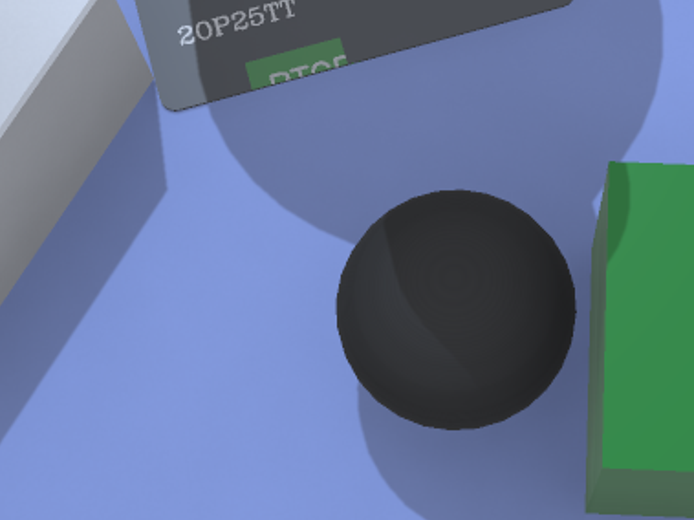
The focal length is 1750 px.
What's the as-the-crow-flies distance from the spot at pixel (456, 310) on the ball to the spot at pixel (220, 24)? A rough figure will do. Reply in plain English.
They're about 0.09 m apart.
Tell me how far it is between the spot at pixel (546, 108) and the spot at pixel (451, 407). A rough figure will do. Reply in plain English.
Approximately 0.07 m.
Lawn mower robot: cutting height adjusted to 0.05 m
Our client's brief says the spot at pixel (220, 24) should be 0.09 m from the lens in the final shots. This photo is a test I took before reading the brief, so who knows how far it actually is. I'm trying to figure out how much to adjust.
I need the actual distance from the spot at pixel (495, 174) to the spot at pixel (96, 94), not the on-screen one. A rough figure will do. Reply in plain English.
About 0.08 m apart.
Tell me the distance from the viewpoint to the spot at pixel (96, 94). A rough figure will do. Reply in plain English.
Looks like 0.33 m.
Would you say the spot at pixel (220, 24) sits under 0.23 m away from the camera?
Nope.
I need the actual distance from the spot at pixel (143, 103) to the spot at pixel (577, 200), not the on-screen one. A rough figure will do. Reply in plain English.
Somewhere around 0.09 m.
